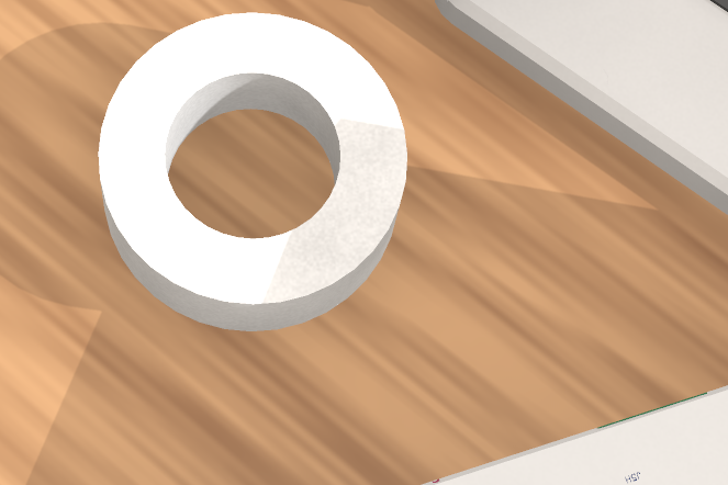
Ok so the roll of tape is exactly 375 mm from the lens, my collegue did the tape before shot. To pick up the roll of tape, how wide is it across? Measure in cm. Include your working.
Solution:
Distance: about 37.5 cm, as given
Endpoints: (100, 171), (405, 171)
Size in pixels = 405 - 100 = 305 px
Focal length: about 2140 px
True size = distance * size in pixels / focal length = 37.5 * 305 / 2140 = 5.3 cm
